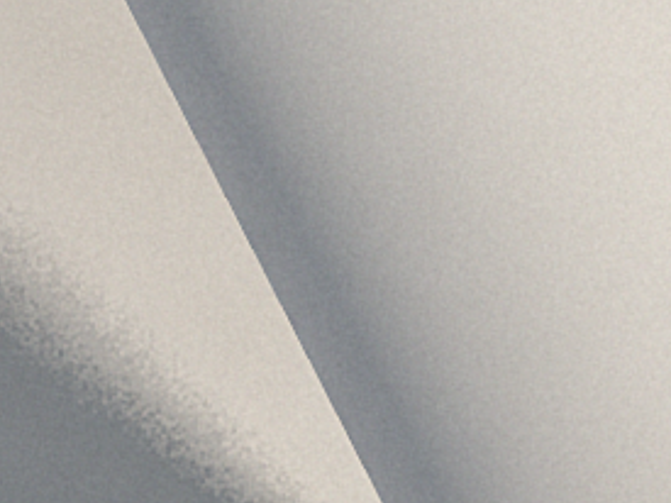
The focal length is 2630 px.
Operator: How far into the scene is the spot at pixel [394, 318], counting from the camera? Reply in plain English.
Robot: Depth: 29.4 cm.
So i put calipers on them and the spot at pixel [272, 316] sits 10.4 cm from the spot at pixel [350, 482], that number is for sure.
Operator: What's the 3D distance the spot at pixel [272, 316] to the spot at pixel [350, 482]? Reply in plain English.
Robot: That's given as 10.4 cm.
